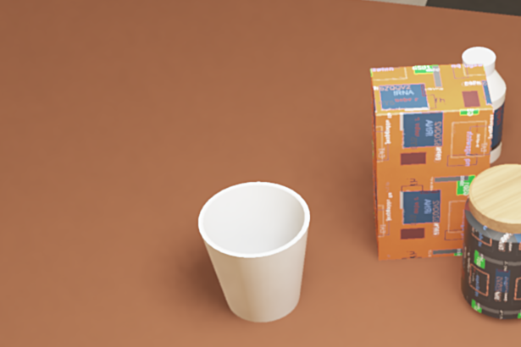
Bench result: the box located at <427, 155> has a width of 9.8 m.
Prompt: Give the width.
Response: About 9.8 cm, going by the photo. Is 9.8 m a typo?

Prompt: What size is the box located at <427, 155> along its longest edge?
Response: Approximately 17.3 cm.

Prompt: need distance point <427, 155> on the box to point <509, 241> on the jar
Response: The distance is about 10.6 cm.

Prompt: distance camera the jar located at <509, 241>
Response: Somewhere near 99.3 cm.

